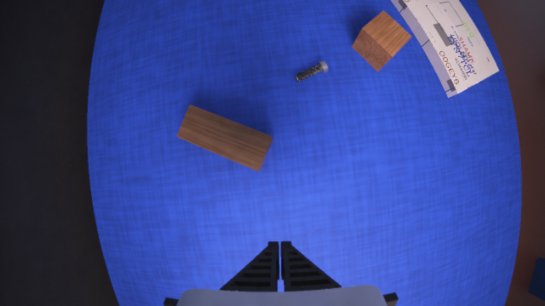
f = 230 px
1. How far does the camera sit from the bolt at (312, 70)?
0.256 m.
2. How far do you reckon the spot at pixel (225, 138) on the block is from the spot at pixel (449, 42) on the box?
0.332 m.
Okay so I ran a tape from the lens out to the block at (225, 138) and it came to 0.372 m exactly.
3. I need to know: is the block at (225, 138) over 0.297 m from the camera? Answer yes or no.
Yes.
